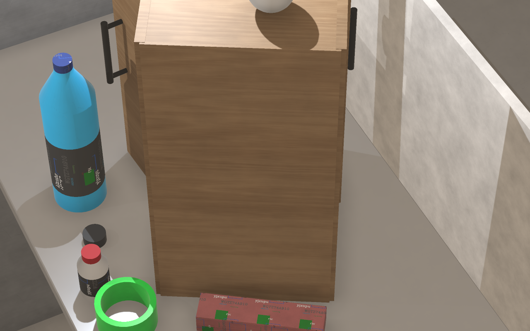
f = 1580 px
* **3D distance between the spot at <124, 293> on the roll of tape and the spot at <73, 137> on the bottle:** 0.26 metres
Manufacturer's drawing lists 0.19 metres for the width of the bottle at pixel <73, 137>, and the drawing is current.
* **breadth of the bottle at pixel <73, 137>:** 0.19 metres
